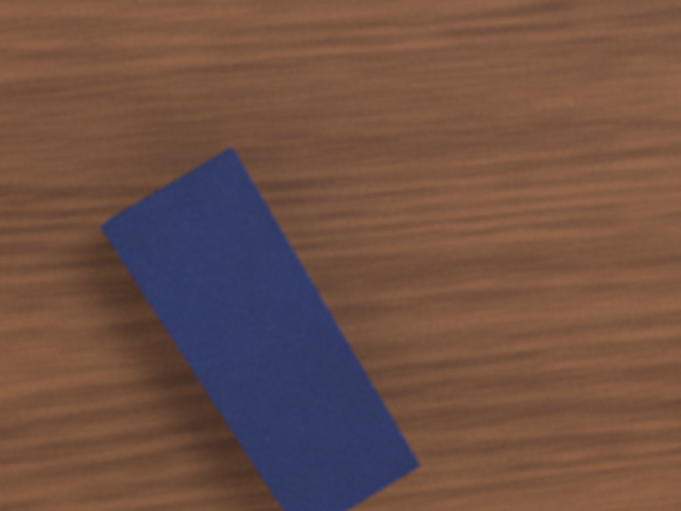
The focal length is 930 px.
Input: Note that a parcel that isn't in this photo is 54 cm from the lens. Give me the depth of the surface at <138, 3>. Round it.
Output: 29 cm.
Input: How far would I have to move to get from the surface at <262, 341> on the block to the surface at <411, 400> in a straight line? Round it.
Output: 7 cm.
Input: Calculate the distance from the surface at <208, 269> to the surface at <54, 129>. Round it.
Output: 7 cm.
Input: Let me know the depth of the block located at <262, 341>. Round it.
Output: 28 cm.
